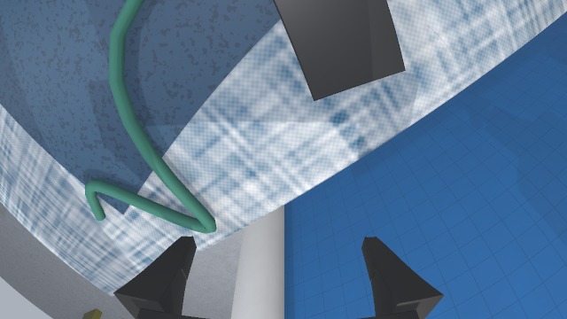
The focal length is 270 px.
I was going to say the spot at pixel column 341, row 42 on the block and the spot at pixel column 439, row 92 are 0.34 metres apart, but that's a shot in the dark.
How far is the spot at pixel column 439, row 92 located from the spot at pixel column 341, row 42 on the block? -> around 0.056 metres
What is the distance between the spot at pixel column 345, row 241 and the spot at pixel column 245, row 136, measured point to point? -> around 0.362 metres
